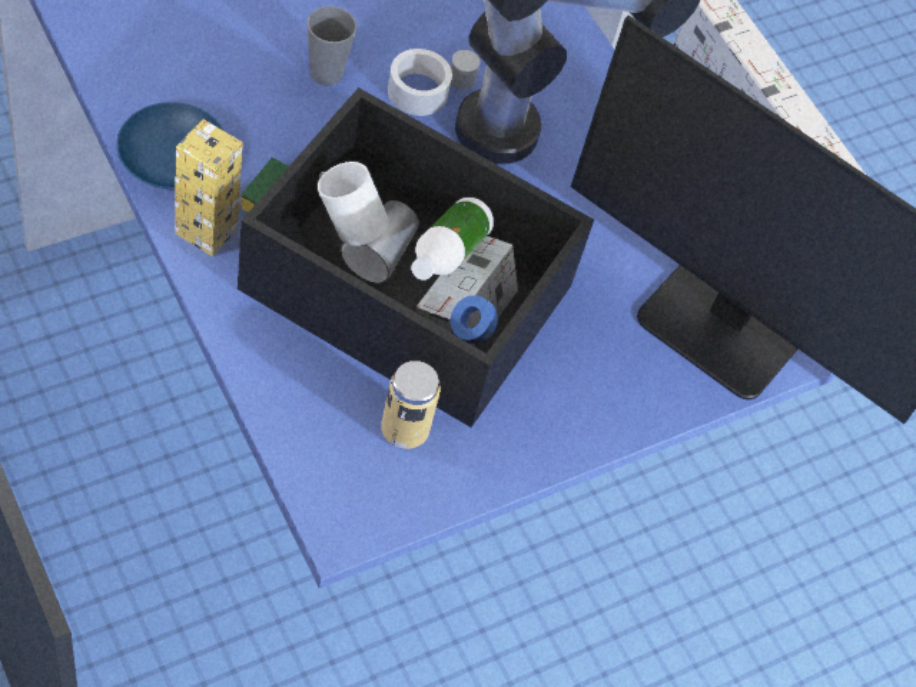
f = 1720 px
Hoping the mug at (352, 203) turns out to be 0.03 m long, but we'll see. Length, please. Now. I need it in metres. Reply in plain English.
Along its longest axis, the mug at (352, 203) measures 0.12 m.
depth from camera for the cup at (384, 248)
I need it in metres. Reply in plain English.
In camera coordinates, the cup at (384, 248) has a depth of 2.48 m.
